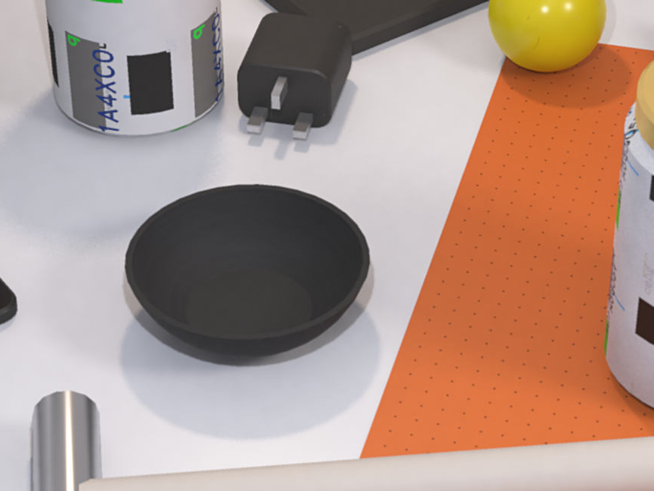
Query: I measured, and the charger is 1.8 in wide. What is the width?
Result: 1.8 in
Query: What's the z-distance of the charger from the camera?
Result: approx. 36.8 in
